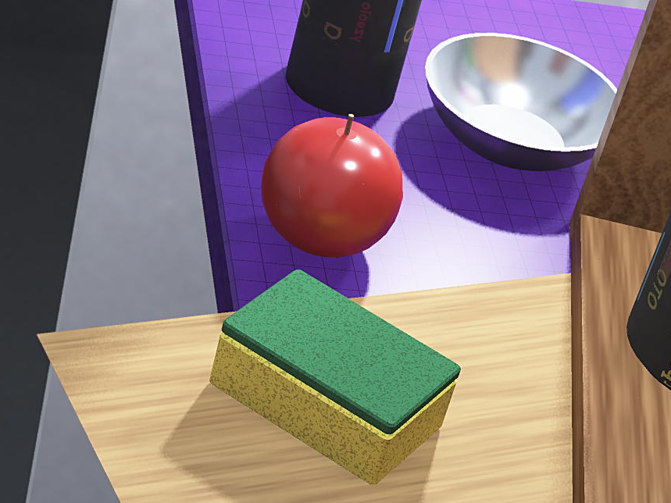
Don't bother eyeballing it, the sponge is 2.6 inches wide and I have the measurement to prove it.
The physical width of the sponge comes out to 2.6 inches.
